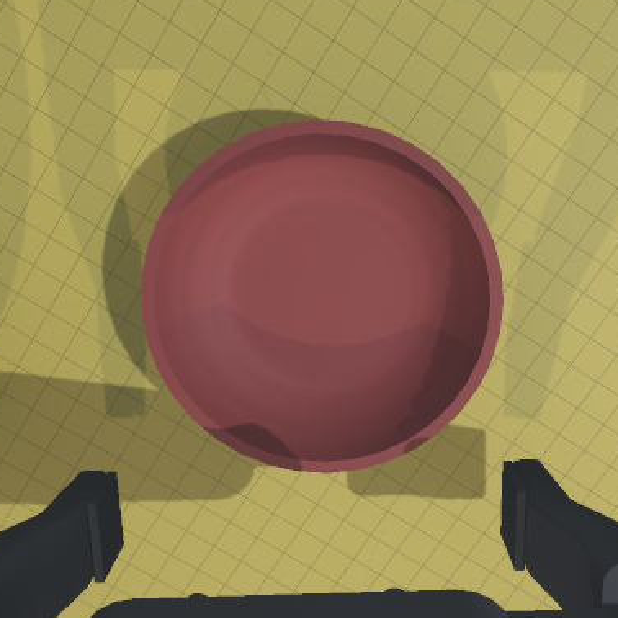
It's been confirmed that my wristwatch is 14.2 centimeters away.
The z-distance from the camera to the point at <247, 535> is 19.2 centimeters.
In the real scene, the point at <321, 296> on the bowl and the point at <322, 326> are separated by 0.8 centimeters, point to point.
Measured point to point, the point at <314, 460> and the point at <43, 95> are 11.1 centimeters apart.
